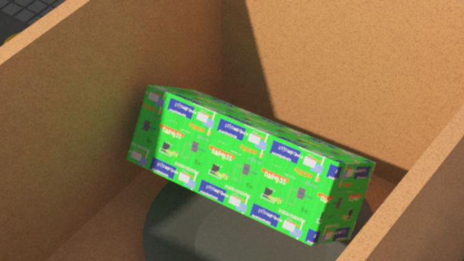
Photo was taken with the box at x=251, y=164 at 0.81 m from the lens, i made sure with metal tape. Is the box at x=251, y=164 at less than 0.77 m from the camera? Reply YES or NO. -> NO
